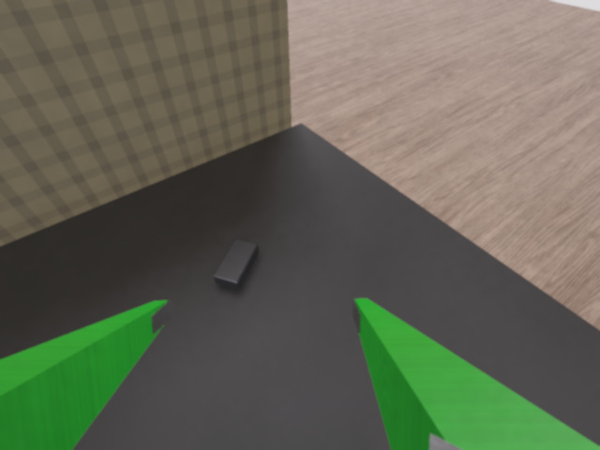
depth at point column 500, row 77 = 88.1 inches
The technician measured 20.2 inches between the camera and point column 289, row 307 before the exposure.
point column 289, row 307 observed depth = 20.2 inches
